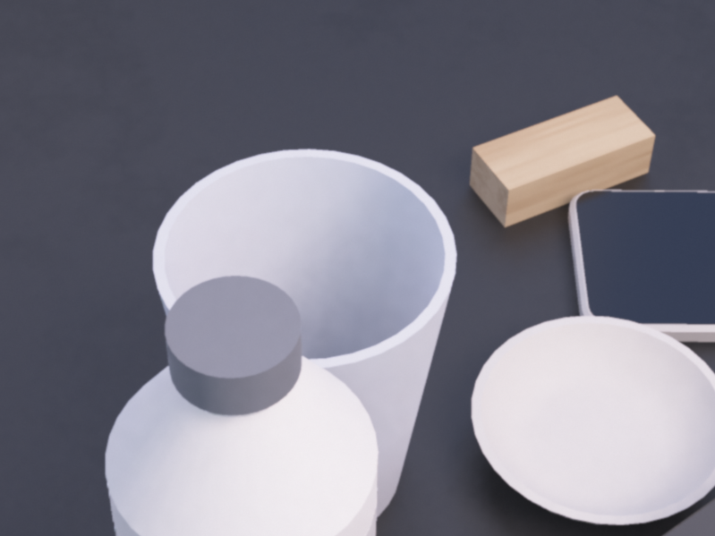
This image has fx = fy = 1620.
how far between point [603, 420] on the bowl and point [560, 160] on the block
about 10.9 cm

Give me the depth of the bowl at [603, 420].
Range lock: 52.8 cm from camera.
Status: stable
52.8 cm

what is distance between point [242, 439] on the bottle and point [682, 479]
about 19.7 cm

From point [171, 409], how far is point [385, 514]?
about 15.5 cm

